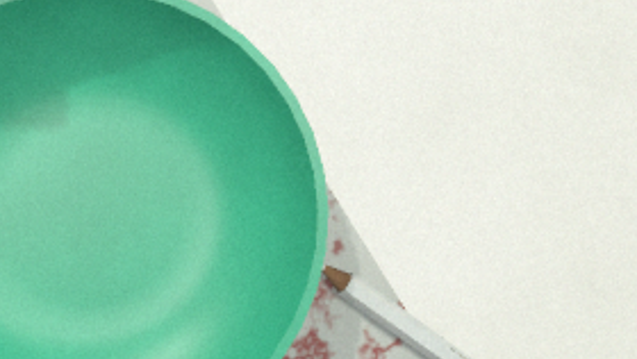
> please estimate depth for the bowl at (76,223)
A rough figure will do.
About 26 centimetres
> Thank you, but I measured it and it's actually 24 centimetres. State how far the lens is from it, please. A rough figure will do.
24 centimetres
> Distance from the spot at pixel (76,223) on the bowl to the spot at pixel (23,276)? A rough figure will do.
About 2 centimetres
